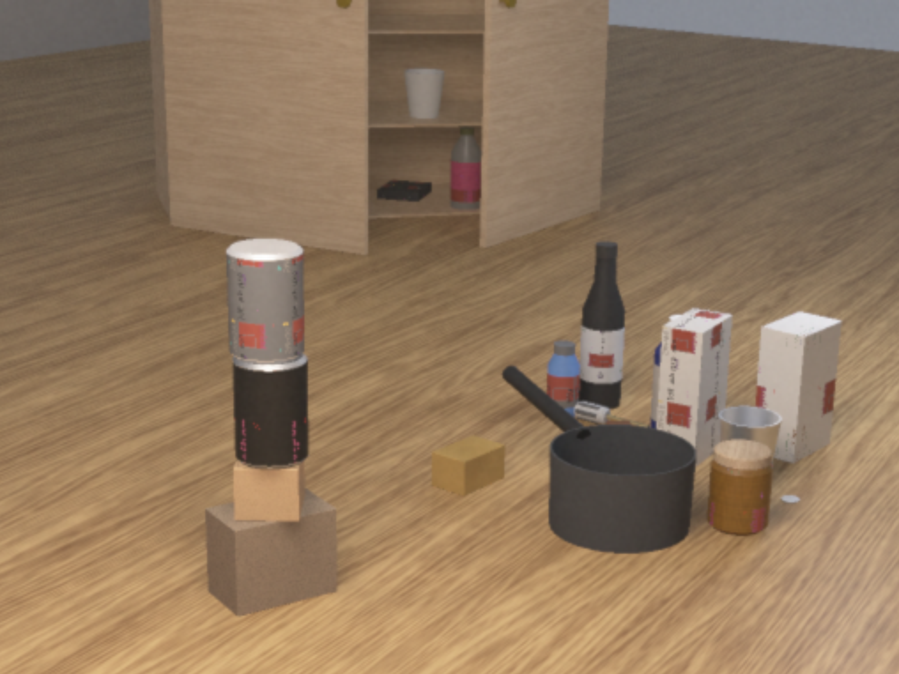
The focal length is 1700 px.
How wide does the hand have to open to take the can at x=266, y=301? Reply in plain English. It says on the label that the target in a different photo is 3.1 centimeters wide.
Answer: That'd be about 7 centimeters.
